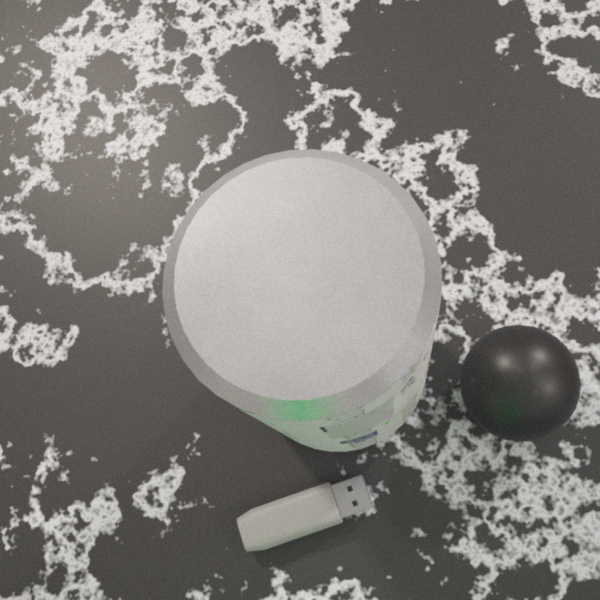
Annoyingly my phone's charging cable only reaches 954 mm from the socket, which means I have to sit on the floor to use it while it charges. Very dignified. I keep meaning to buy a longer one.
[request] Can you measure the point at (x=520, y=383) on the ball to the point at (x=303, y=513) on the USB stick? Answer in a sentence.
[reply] It's about 89 mm.
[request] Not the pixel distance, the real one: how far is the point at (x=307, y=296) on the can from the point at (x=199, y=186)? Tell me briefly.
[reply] About 158 mm, straight-line.
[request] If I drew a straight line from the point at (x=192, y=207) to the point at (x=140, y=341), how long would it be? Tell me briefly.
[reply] Somewhere around 130 mm.
